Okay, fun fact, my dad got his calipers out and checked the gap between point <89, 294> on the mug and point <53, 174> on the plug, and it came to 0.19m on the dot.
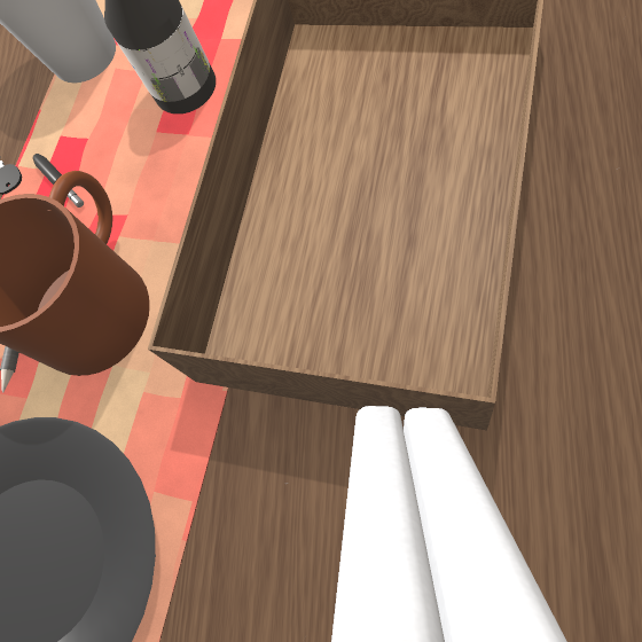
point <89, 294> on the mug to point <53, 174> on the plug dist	0.19m
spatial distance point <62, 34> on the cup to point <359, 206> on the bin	0.304m
